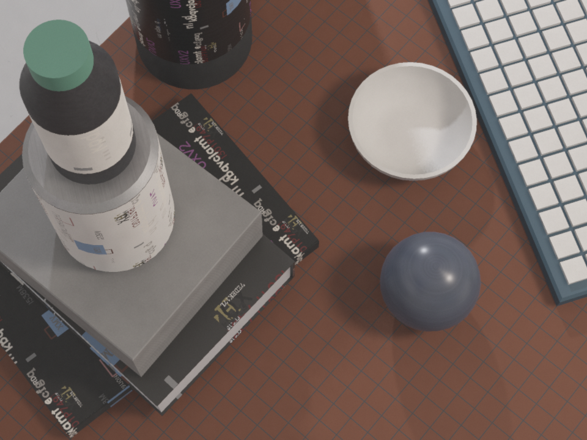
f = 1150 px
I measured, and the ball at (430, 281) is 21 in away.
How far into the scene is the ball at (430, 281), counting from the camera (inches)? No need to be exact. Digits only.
21
